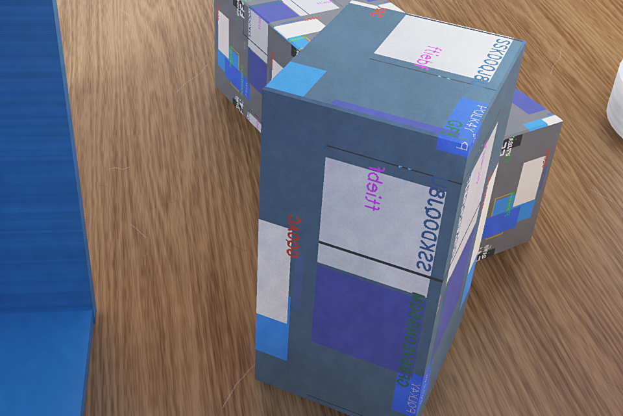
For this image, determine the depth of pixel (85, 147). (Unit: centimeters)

about 46.1 cm

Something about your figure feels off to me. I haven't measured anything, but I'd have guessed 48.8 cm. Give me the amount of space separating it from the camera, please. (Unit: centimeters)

about 46.1 cm

